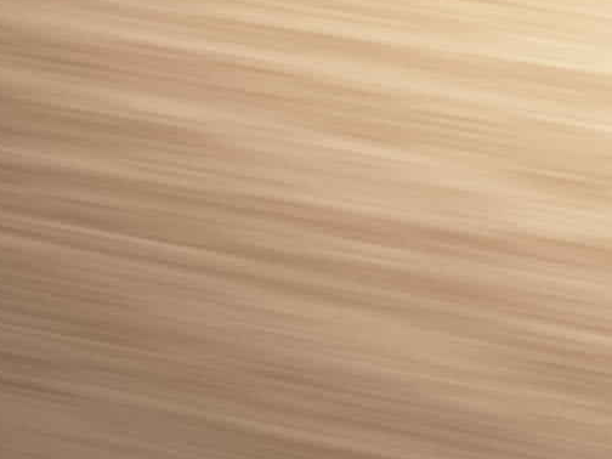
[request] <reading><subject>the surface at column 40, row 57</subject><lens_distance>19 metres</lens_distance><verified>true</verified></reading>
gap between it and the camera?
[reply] Roughly 0.485 metres. The 19 metres figure must have the wrong number or unit.
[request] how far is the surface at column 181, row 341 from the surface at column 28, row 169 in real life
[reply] 0.035 metres
